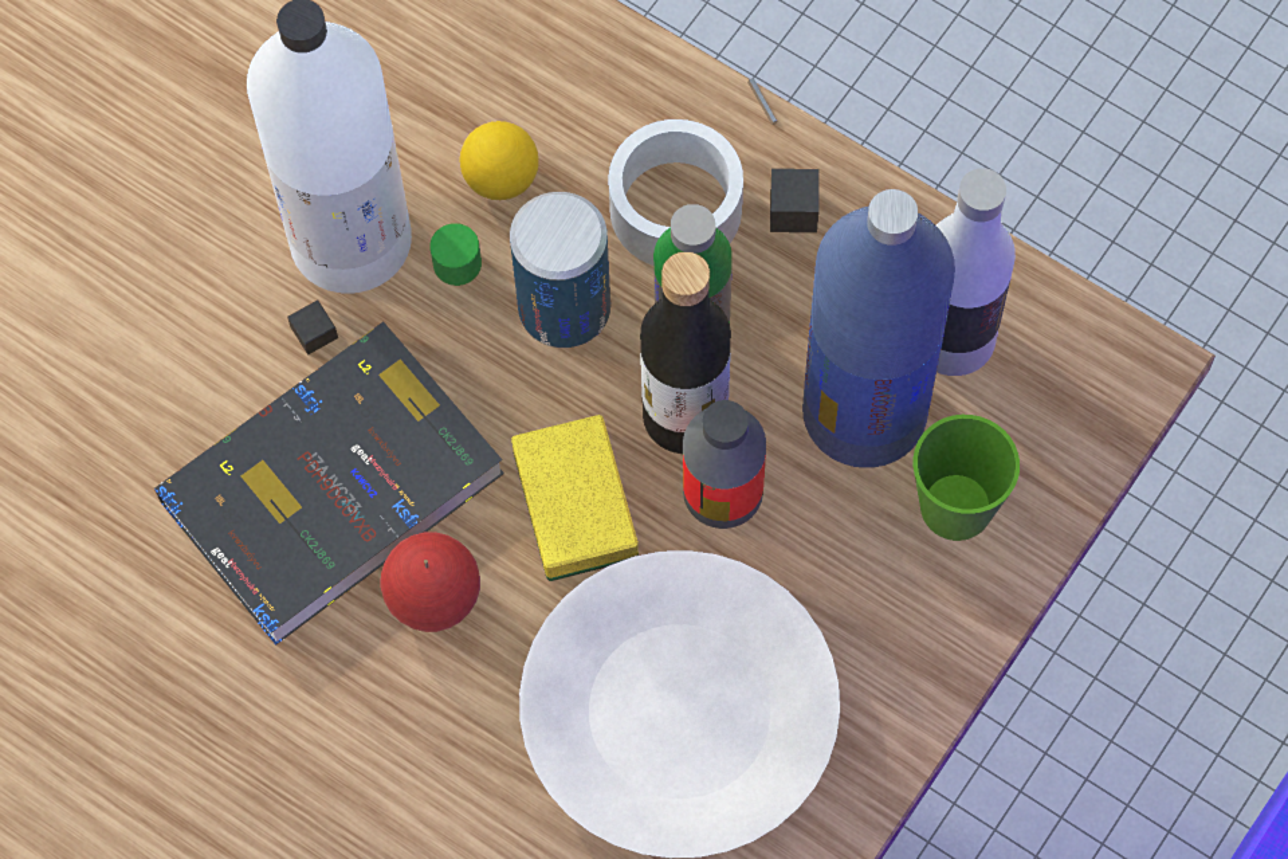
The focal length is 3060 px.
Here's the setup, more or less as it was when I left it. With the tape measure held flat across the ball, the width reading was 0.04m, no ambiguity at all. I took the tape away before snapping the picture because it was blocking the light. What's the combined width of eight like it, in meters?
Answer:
0.32
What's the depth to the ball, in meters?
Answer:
1.57
